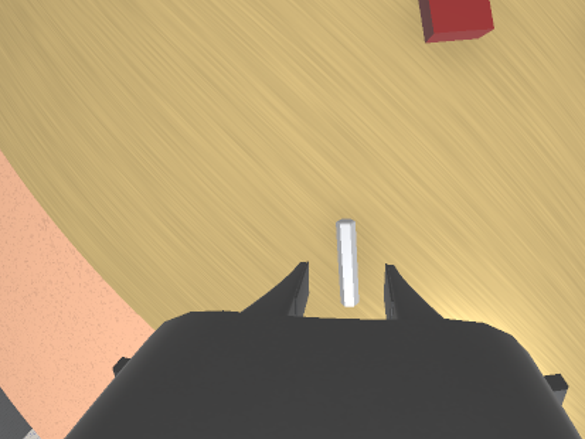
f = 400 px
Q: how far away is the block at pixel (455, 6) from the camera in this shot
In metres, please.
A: Roughly 0.116 metres.
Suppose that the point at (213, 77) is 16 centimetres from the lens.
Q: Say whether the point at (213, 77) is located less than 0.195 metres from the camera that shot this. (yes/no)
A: Yes.
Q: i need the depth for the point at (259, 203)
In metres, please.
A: Roughly 0.171 metres.
